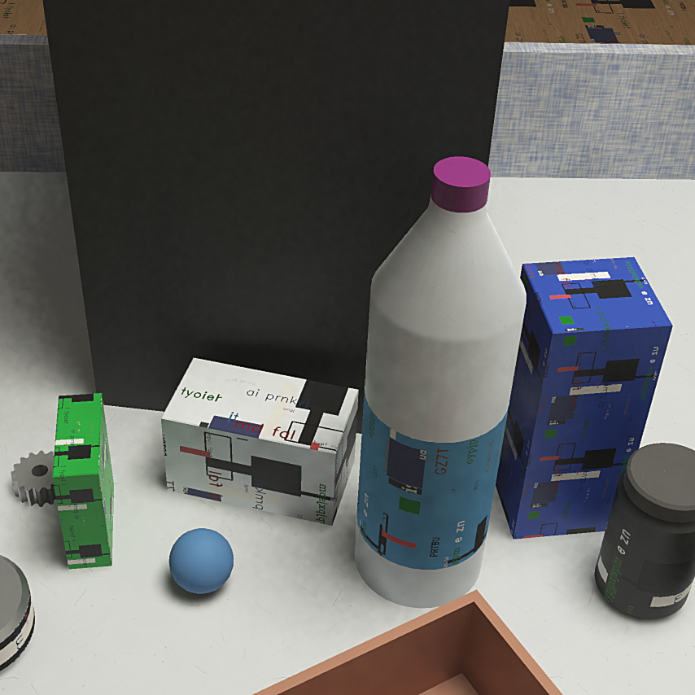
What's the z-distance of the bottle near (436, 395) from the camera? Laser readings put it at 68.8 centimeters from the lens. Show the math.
Distance ≈ 68.8 cm (given)
No estimate is needed, so the answer is 68.8 cm.
